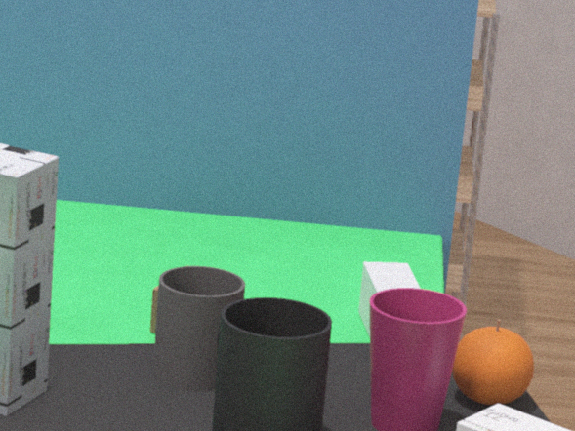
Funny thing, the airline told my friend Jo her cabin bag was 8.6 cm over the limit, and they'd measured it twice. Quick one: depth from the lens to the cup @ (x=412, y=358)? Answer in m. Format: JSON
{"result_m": 1.92}

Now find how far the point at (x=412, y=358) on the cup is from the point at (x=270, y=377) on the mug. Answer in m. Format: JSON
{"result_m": 0.13}

